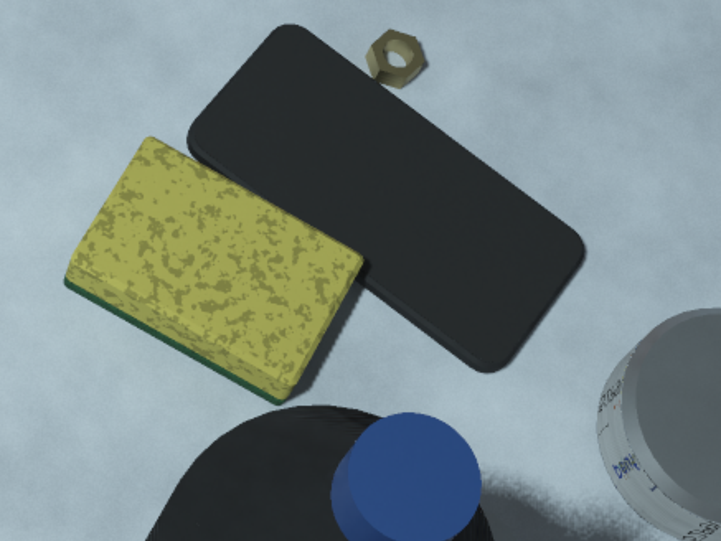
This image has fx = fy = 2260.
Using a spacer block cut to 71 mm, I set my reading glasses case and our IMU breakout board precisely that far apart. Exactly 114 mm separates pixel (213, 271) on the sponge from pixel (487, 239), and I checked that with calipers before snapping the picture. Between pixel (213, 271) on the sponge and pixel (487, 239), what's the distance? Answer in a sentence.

It comes to 114 mm.

